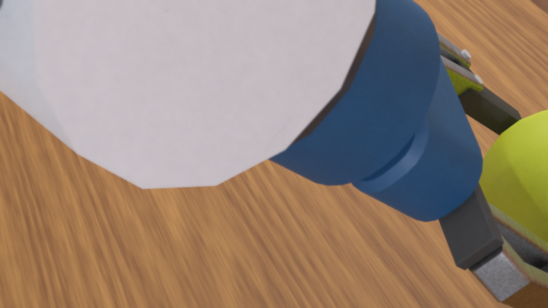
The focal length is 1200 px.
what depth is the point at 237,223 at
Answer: It's about 66.6 cm away.
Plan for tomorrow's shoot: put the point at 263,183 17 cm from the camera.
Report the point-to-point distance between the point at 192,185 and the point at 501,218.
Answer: They're about 13.6 cm apart.
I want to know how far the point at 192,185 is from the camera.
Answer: 31.8 cm, roughly.
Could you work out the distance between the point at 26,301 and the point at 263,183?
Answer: Just about 15.1 cm.
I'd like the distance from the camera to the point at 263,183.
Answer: Roughly 69.5 cm.
